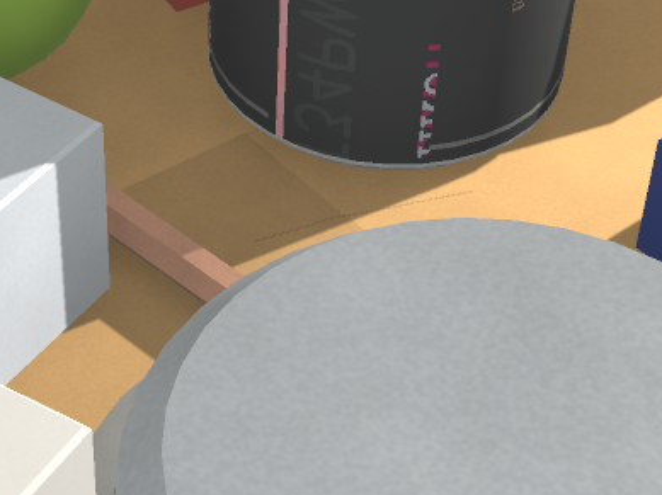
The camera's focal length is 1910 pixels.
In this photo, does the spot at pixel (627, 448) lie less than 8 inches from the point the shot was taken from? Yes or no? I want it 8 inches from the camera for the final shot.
Yes
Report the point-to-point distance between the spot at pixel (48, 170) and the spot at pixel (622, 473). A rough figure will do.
7 inches
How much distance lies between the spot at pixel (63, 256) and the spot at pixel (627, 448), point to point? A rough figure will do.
7 inches
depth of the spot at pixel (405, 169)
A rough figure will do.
15 inches
